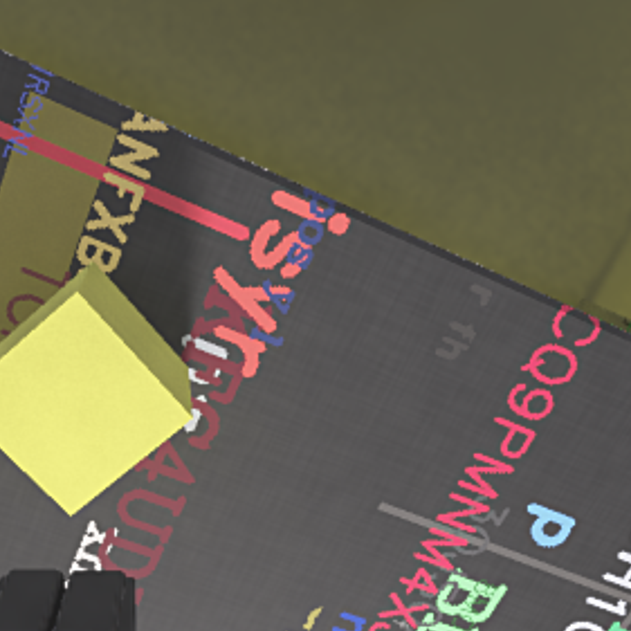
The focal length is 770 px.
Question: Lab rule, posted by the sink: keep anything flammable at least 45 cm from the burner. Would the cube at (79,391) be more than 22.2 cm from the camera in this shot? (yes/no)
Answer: no

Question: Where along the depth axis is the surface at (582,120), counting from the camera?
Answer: Measured from the camera, the surface at (582,120) is 116.6 cm away.

